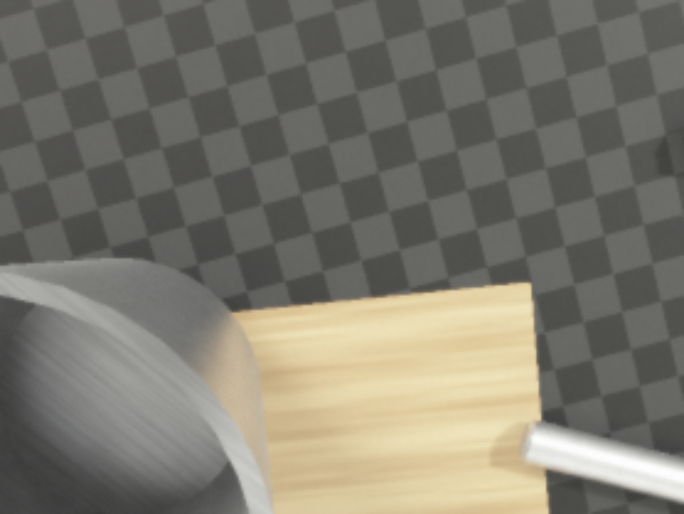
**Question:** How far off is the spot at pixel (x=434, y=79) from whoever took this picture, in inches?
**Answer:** 10 inches

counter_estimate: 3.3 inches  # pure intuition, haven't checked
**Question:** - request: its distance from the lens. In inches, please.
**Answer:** 10 inches

